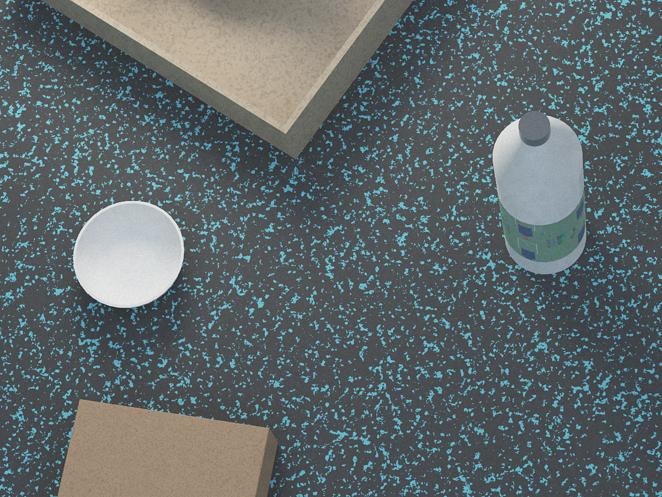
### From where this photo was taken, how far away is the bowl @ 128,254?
approximately 2.34 metres

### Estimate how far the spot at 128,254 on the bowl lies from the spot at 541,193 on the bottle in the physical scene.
approximately 0.52 metres

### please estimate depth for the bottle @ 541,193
approximately 2.05 metres

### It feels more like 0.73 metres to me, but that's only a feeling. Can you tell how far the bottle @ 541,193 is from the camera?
approximately 2.05 metres

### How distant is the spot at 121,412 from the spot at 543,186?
approximately 0.52 metres

